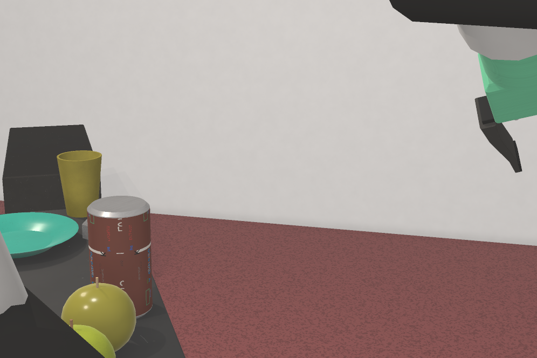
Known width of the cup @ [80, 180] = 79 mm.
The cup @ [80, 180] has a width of 79 mm.
